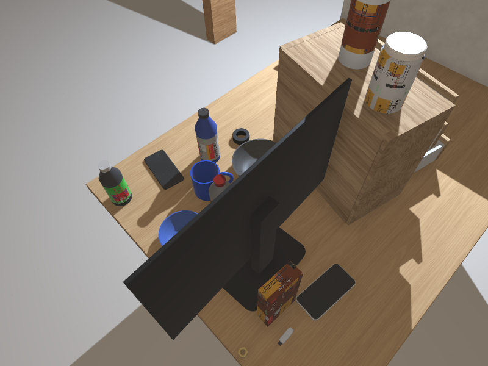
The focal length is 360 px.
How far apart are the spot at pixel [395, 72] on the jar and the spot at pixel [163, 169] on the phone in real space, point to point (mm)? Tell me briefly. Estimated: 694mm.
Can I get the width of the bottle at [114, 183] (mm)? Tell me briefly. Somewhere near 54mm.
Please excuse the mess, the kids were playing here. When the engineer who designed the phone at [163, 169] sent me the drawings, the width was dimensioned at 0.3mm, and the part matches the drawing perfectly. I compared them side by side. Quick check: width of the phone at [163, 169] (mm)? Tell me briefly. It looks closer to 68mm, so I'd double-check that 0.3mm.
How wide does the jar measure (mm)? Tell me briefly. 76mm
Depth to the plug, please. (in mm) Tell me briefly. That's 802mm.
